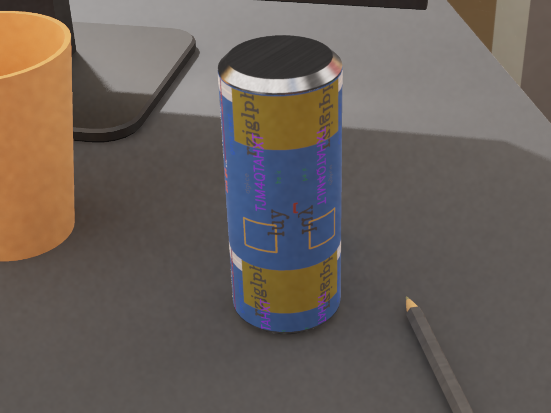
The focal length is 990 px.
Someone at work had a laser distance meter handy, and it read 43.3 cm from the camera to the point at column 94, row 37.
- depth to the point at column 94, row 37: 43.3 cm.
